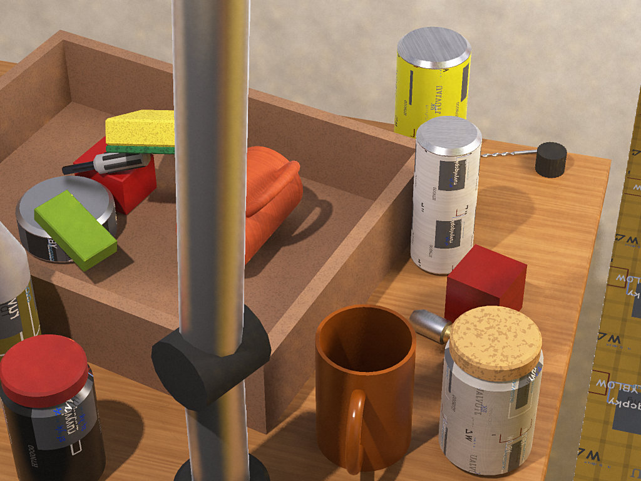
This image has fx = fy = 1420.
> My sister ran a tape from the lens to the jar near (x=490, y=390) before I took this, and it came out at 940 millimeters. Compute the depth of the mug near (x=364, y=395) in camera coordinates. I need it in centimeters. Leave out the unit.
94.9
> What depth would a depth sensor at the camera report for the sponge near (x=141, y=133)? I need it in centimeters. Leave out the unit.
112.6
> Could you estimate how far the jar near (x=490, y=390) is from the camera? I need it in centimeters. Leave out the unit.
94
